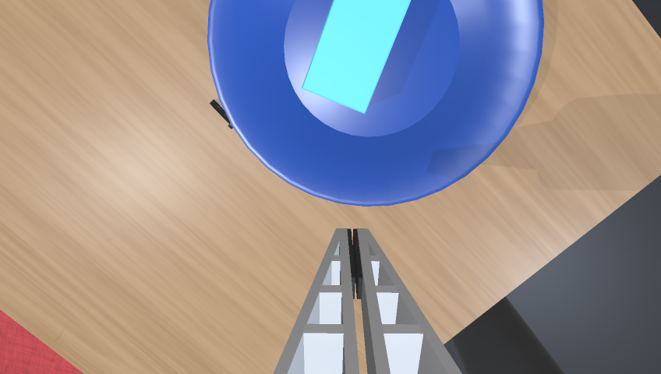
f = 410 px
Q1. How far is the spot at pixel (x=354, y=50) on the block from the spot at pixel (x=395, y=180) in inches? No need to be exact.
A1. 3

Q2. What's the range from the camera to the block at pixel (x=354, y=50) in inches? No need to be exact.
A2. 8

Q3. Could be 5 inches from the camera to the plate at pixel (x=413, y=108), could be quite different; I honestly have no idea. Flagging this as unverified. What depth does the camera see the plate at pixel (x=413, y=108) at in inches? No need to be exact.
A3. 9

